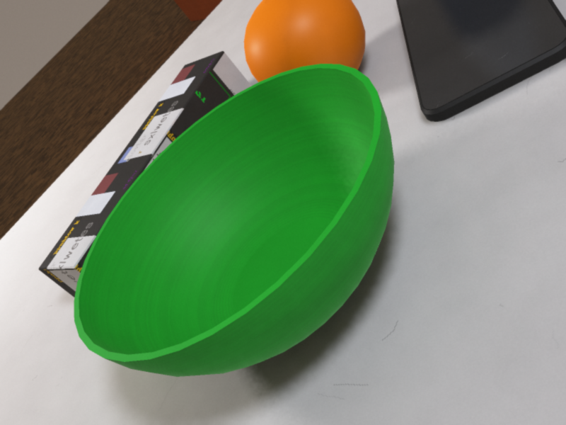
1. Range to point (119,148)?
about 59.2 cm
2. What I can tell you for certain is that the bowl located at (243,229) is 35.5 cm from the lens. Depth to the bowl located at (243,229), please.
35.5 cm
